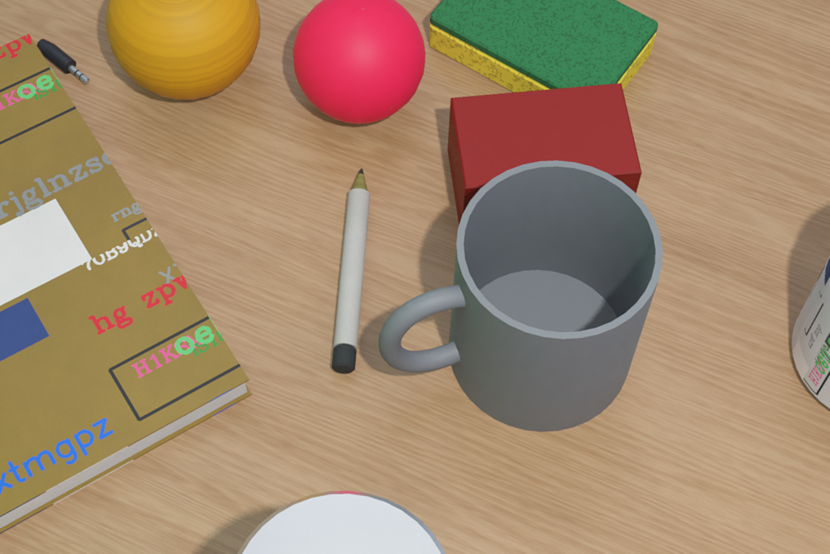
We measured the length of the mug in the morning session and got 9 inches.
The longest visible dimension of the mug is 9 inches.
